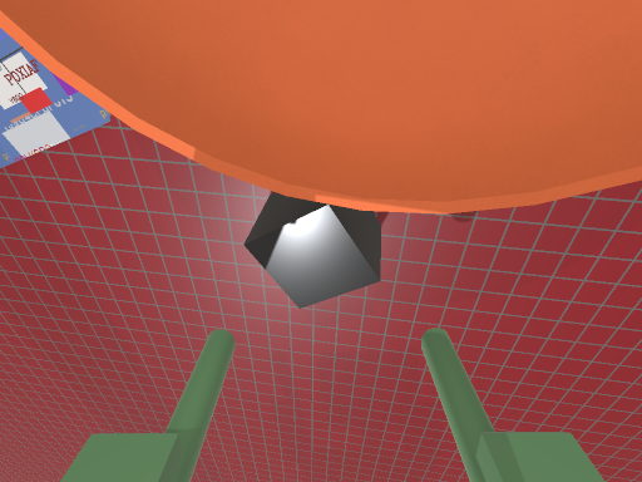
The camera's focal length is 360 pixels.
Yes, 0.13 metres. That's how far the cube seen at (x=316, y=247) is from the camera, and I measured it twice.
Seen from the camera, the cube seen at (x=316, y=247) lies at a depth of 0.13 metres.
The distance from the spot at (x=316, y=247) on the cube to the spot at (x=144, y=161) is 0.094 metres.
